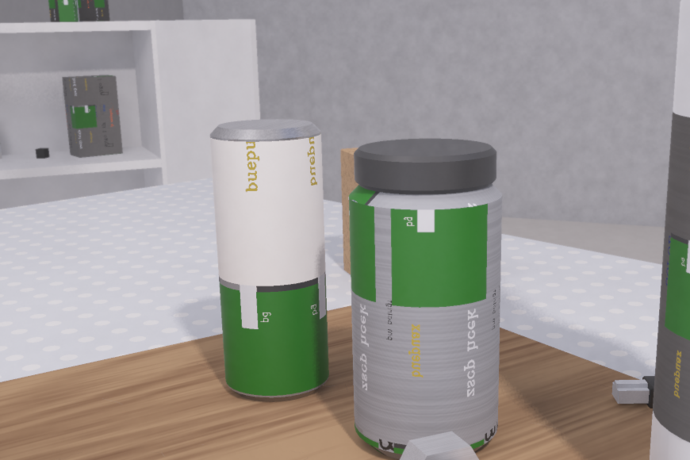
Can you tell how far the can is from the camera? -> 44.4 cm
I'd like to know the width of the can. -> 5.2 cm
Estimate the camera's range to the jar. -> 37.5 cm
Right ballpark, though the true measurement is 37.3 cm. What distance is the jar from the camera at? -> 37.3 cm
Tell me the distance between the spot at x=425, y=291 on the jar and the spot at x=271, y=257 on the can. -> 9.8 cm
